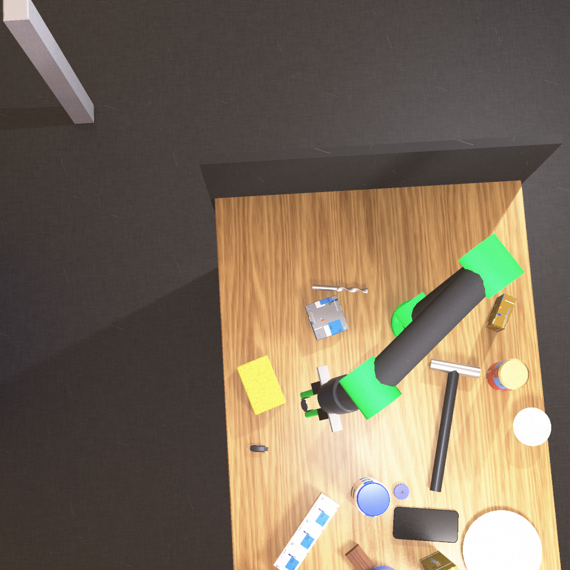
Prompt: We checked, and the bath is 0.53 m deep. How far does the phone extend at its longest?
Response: 0.14 m

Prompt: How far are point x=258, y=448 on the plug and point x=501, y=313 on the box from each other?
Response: 0.61 m

